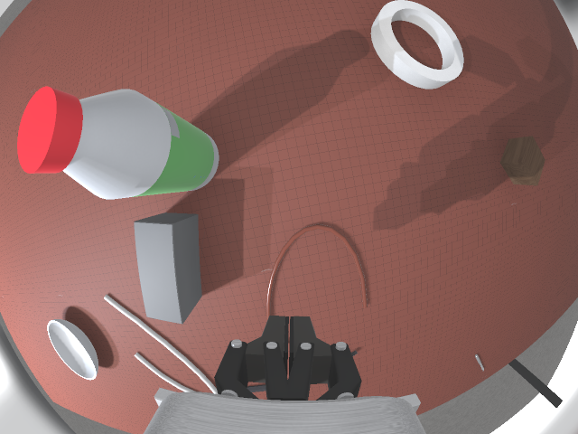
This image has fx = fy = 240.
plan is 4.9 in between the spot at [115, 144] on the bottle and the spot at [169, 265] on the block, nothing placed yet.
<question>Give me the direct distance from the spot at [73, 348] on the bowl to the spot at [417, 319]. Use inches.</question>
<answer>19.4</answer>
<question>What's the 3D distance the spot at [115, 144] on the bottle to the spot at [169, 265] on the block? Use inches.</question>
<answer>4.1</answer>
